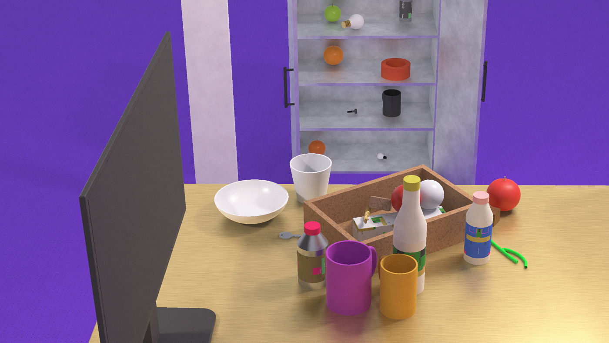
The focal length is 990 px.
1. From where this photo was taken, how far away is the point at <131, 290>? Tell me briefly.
Somewhere near 4.8 ft.
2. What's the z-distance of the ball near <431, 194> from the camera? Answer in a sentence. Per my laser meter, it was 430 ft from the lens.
I think there's been a mix-up: it looks like 6.5 ft, not 430 ft.
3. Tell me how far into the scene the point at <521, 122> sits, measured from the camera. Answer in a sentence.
That's 13.9 ft.
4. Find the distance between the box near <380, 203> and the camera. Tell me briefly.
6.6 ft, roughly.
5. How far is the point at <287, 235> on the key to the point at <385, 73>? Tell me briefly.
roughly 5.9 ft
